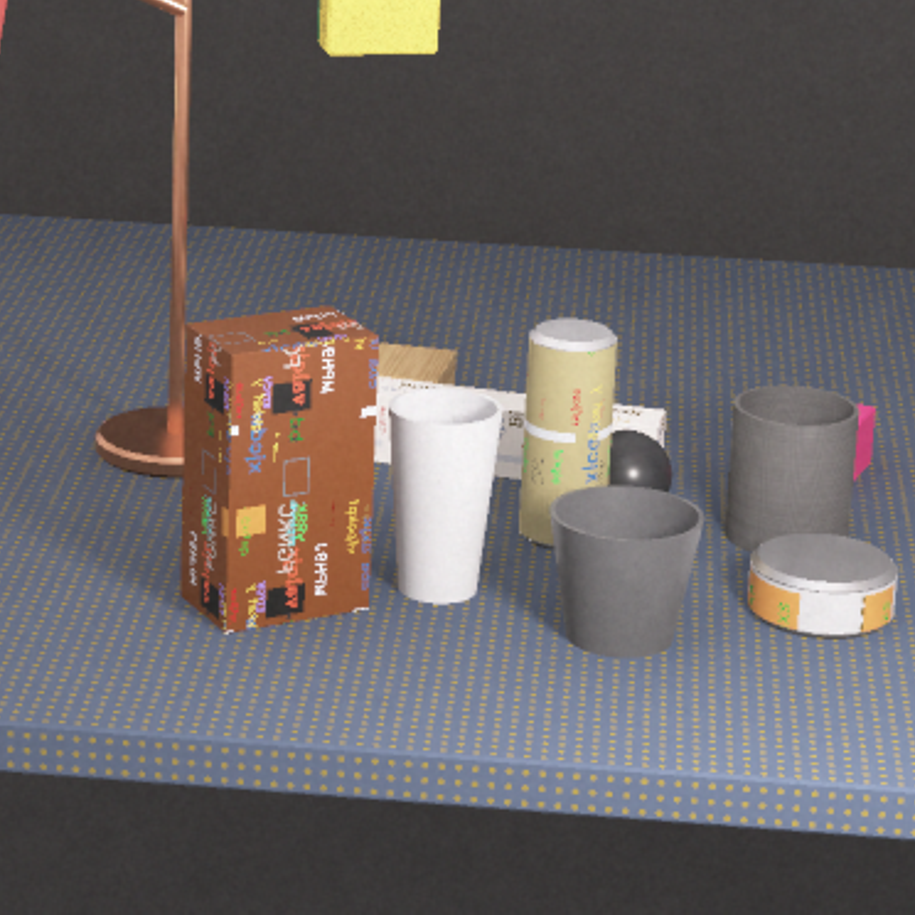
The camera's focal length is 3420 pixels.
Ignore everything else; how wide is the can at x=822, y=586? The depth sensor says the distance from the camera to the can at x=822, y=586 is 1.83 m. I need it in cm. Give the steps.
Depth = 183.0 cm (from the question)
Edge pixels: (748, 586), (894, 586)
Size in pixels = 894 − 748 = 146 px
Actual size = depth × size in pixels ÷ focal length = 183.0 × 146 ÷ 3420 = 7.8 cm
